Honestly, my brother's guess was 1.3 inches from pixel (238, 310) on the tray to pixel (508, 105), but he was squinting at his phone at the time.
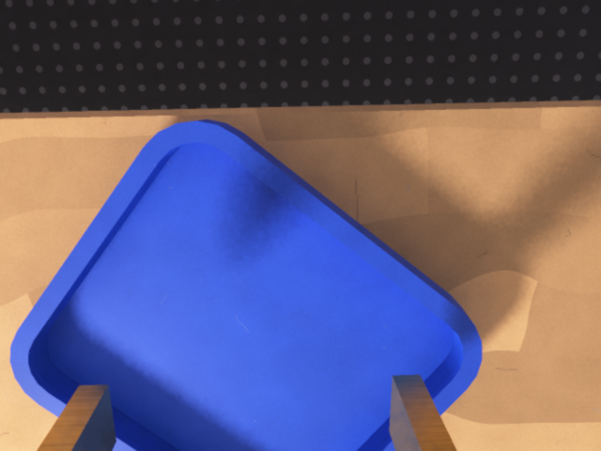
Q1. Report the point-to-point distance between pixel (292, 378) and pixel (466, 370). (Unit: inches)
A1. 2.6 inches.

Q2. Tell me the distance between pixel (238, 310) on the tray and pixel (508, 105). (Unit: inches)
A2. 4.8 inches.

